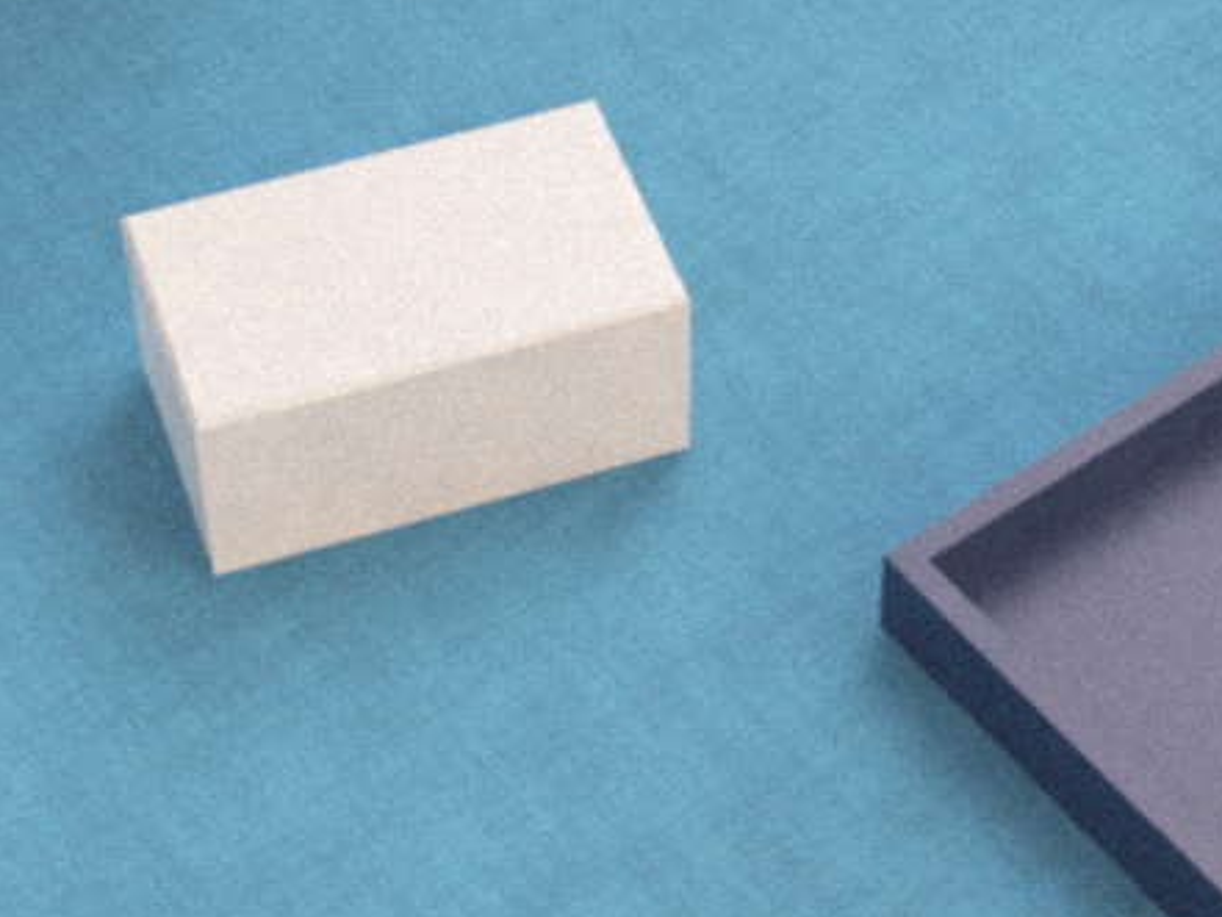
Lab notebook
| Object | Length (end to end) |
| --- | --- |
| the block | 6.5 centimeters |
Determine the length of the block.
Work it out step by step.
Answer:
True size = 6.5 cm (from the question)
No estimate is needed, so the answer is 6.5 cm.
